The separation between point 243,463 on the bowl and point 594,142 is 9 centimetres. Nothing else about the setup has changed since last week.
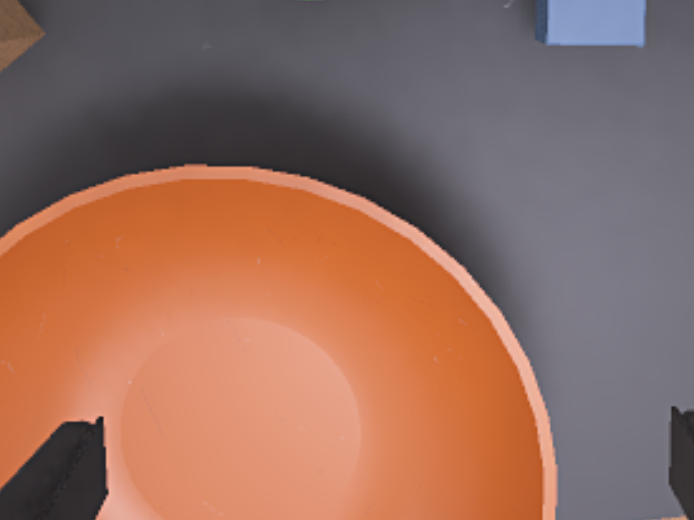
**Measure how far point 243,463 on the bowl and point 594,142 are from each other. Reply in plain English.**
Based on your figure, 9 centimetres.

